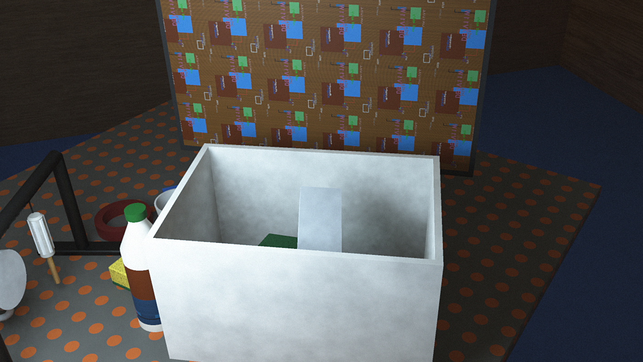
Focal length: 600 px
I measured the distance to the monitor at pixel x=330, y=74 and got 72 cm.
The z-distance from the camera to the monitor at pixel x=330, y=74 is 72 cm.
